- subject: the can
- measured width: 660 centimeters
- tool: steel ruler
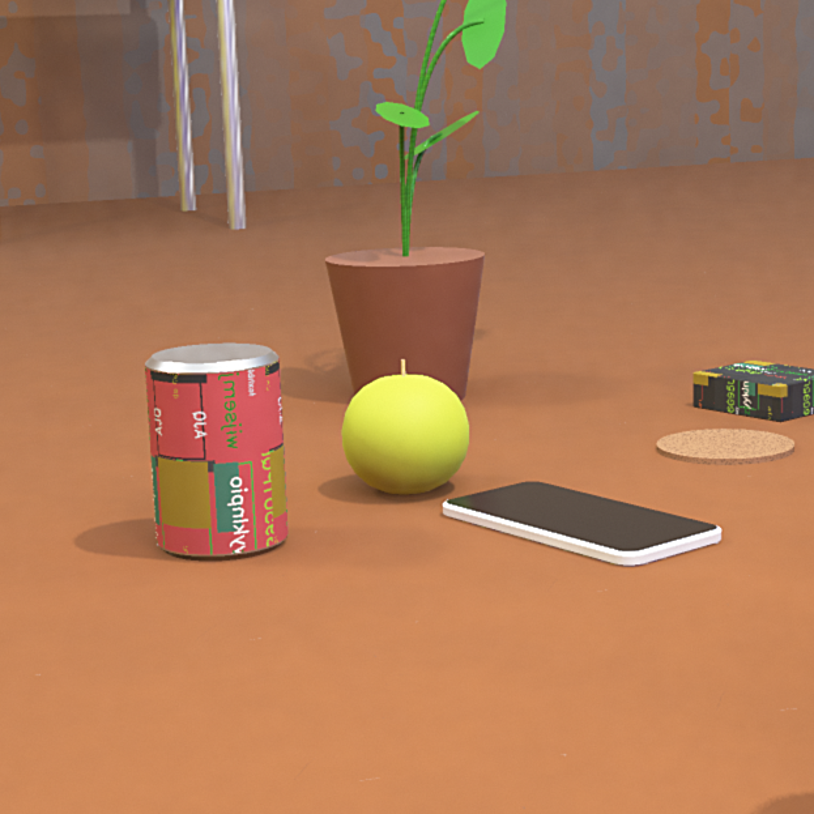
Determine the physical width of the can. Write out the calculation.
660 centimeters can't be right, so I'll go by the picture.
Distance ≈ 98.7 cm
Edge pixels: (150, 456), (282, 447)
Apparent size = √((282 - 150)² + (456 - 447)²) = 132 px
Focal length ≈ 1800 px
Physical size = distance · apparent size / focal length = 98.7 · 132 / 1800 = 7.2 cm
